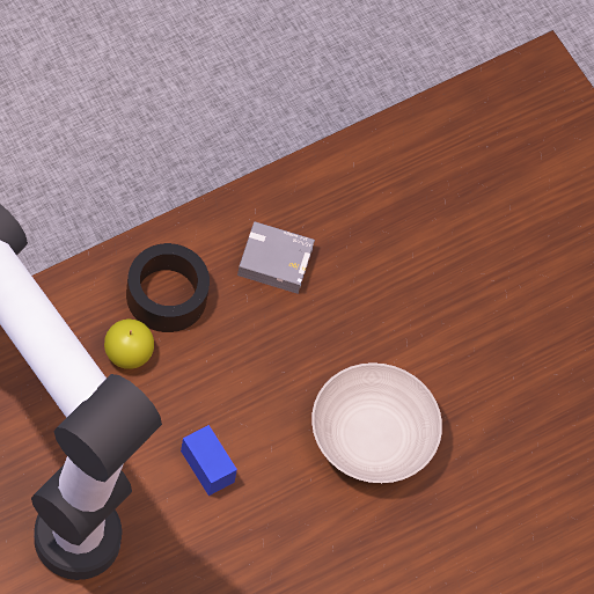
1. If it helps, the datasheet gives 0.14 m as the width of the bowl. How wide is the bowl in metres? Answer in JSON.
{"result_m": 0.14}
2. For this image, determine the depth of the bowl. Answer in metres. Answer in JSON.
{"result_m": 3.23}
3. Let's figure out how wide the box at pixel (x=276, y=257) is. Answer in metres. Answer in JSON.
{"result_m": 0.07}
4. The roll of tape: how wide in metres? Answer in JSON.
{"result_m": 0.09}
